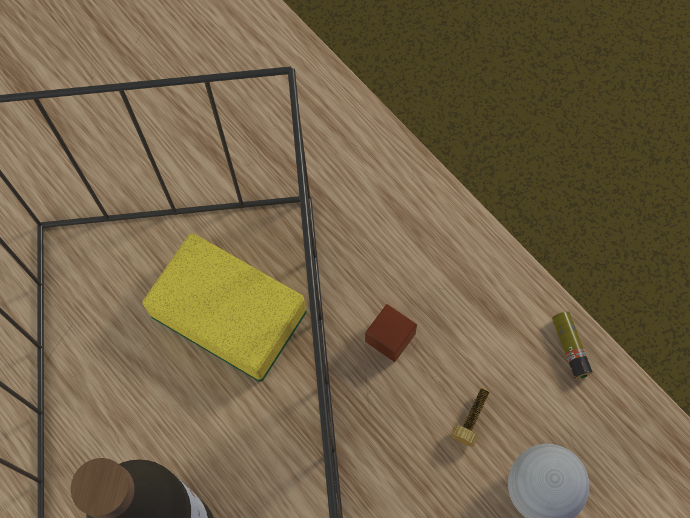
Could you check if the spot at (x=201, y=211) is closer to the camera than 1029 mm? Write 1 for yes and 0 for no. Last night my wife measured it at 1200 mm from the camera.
0
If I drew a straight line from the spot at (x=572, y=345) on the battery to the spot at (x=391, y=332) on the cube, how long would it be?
191 mm
